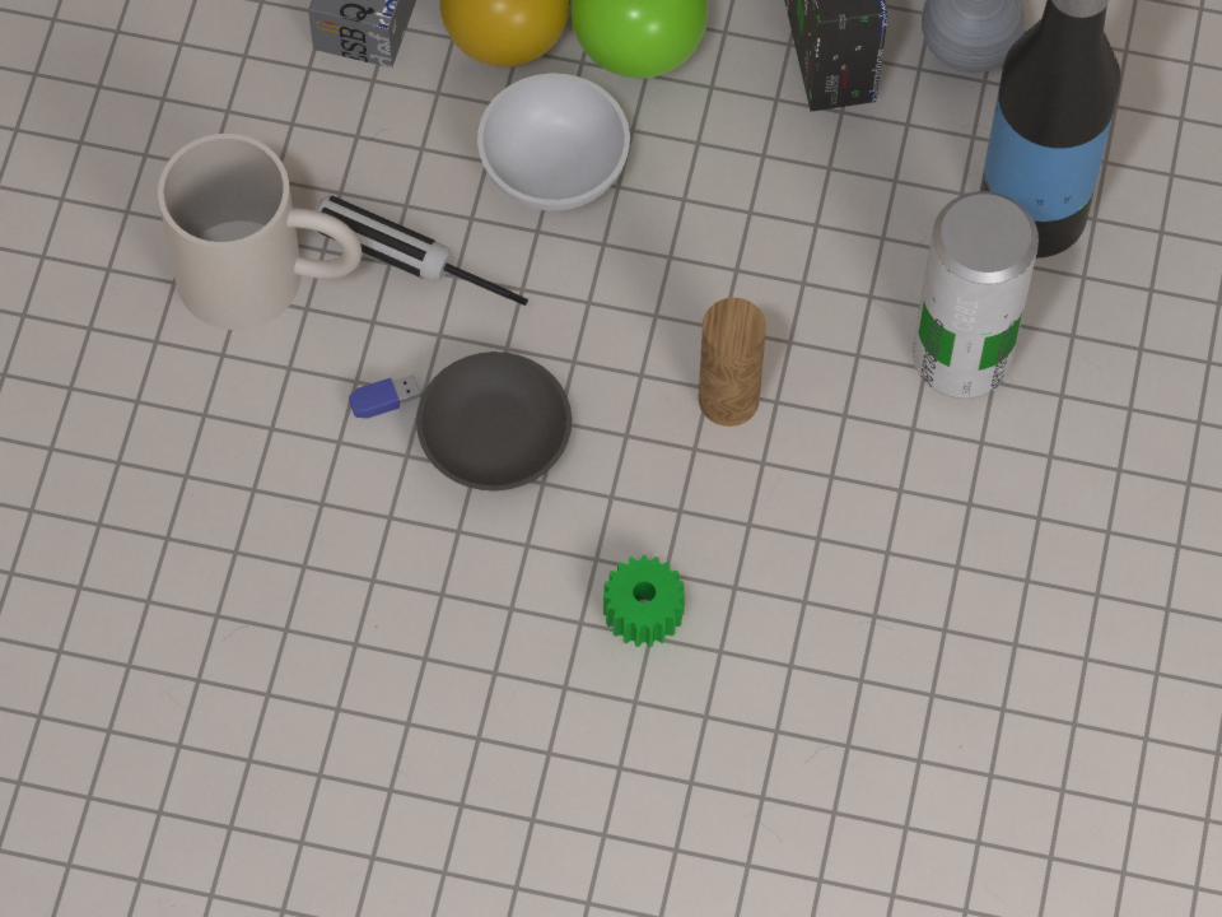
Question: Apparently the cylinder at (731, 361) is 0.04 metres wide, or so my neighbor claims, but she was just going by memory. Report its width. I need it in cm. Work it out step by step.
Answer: Depth: about 187.3 cm
Edges: (701, 359), (761, 364)
Span in pixels = sqrt((761 - 701)^2 + (364 - 359)^2) = 60 px
Focal length: about 3660 px
Real span = depth * span in pixels / focal length = 187.3 * 60 / 3660 = 3.1 cm
